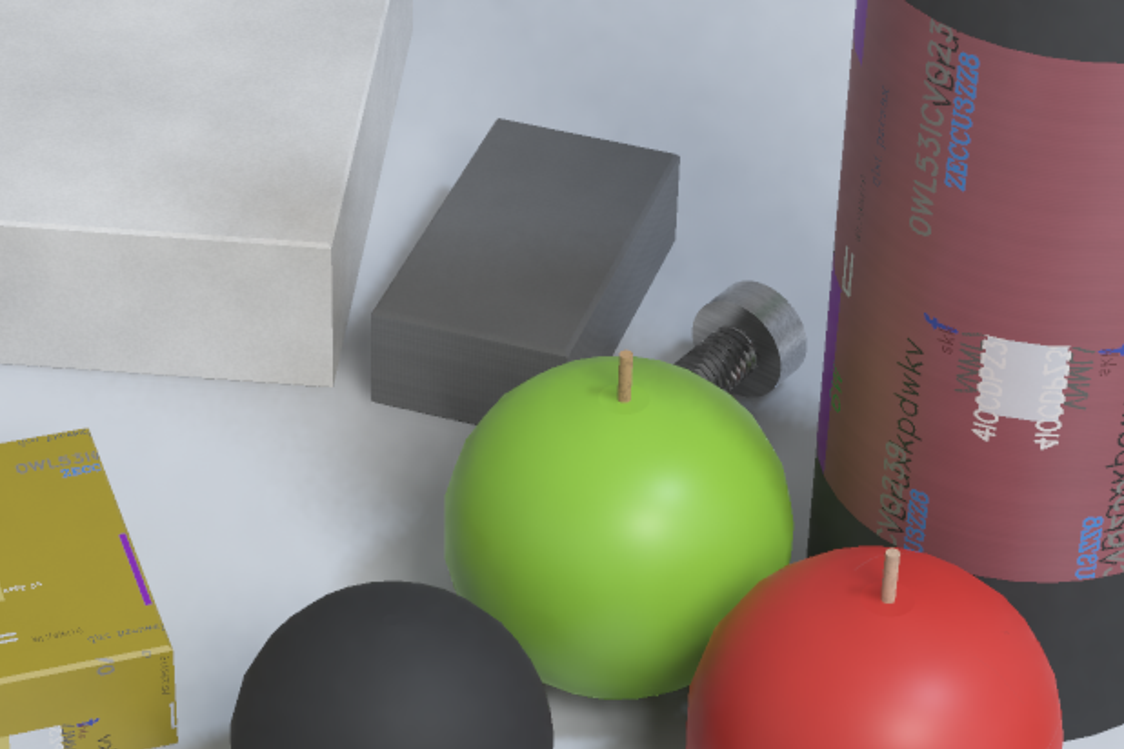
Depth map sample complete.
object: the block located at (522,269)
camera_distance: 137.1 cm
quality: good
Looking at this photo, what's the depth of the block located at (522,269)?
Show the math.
Depth = 137.1 cm (from the question)
Answer: 137.1 cm
